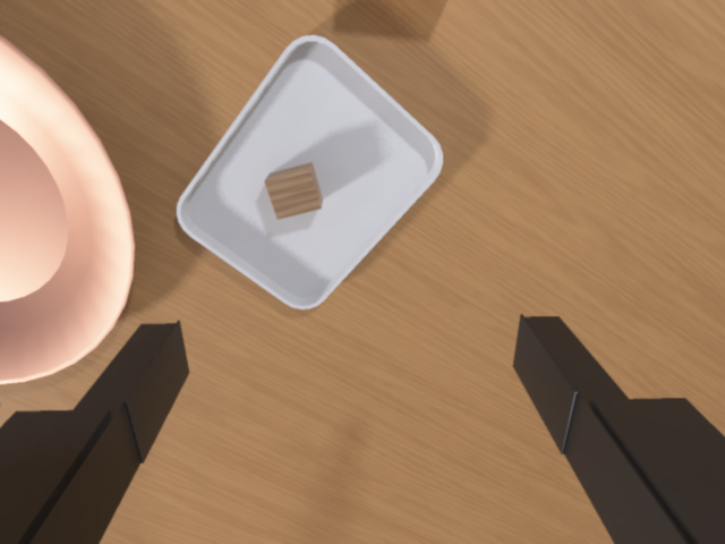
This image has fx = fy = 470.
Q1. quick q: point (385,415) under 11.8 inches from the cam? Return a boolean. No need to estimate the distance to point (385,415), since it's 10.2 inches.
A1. true

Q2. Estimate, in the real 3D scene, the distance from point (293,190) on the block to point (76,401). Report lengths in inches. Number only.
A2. 6.9

